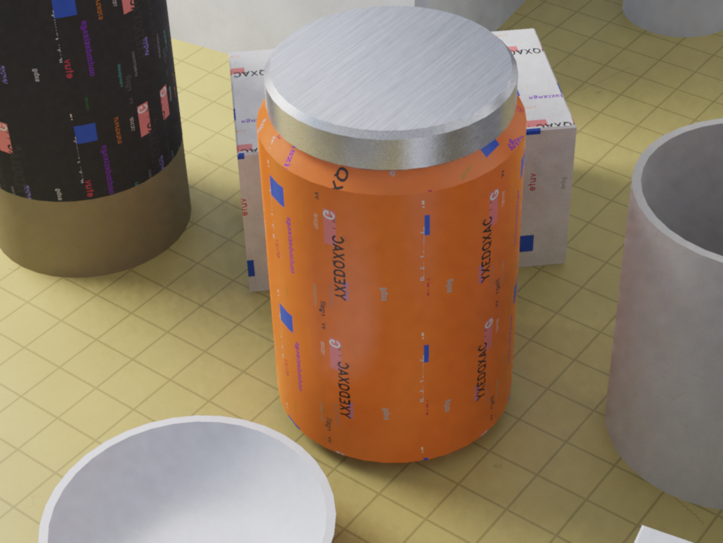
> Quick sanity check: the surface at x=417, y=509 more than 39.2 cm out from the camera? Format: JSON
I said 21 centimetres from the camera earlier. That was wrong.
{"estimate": true}
